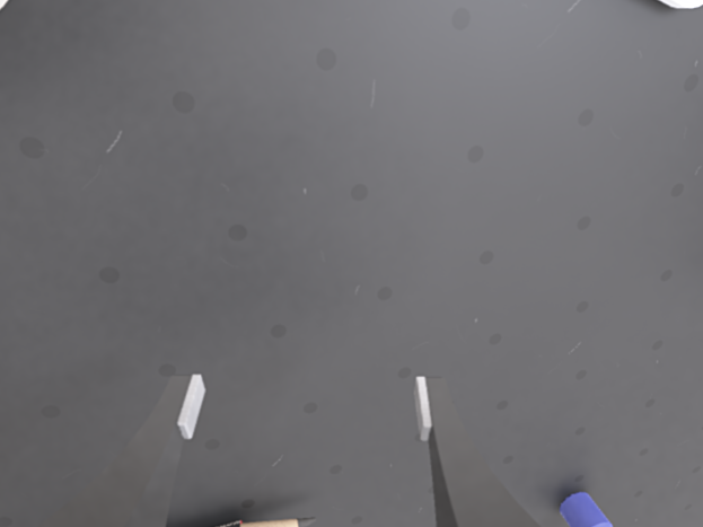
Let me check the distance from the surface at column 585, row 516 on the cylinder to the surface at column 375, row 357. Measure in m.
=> 0.184 metres.
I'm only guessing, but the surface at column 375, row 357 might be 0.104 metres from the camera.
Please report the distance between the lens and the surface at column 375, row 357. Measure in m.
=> 0.198 metres.
